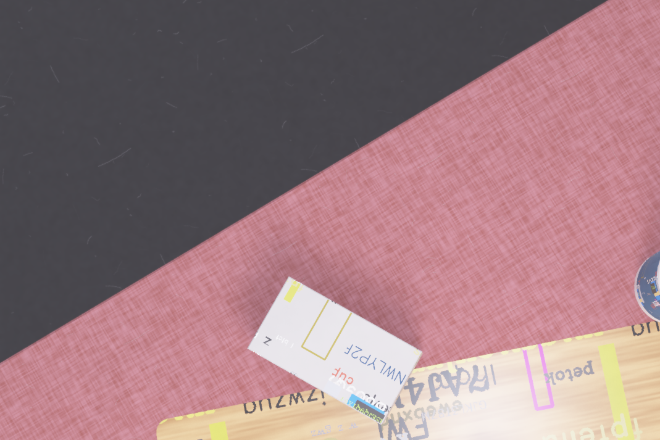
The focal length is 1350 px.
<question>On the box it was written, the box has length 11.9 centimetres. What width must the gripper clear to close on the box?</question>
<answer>6.3 centimetres</answer>
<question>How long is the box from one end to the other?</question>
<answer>11.9 centimetres</answer>
